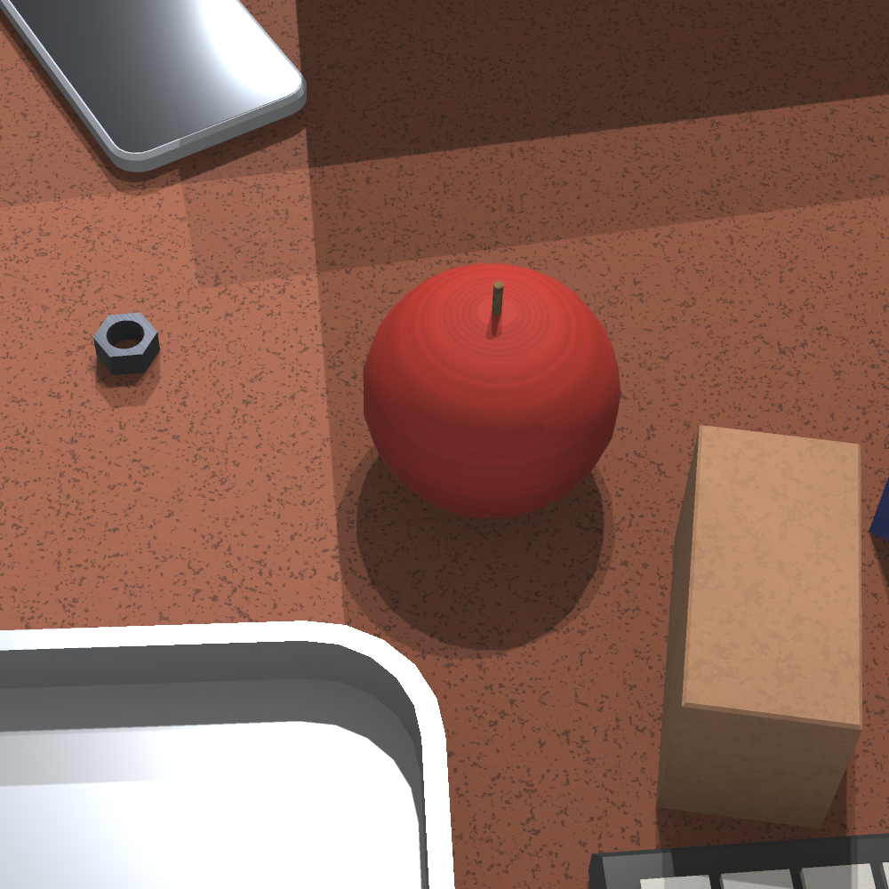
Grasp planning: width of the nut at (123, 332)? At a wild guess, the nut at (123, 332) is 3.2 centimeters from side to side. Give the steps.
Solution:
Distance ≈ 52.8 cm
Opposite edges: (95, 346), (158, 341)
Size in the image = sqrt((158 - 95)^2 + (346 - 341)^2) = 63 px
Focal length ≈ 1830 px
Actual size = distance * size in the image / focal length = 52.8 * 63 / 1830 = 1.8 cm
